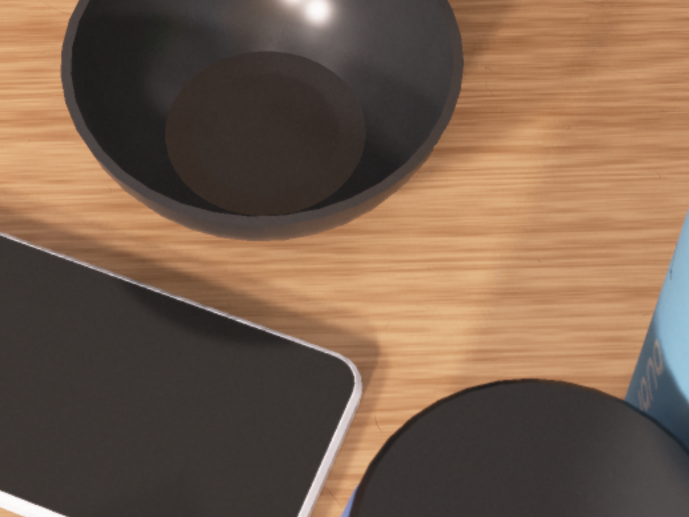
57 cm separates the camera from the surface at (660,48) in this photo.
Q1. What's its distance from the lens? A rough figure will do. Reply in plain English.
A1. The depth is 57 cm.

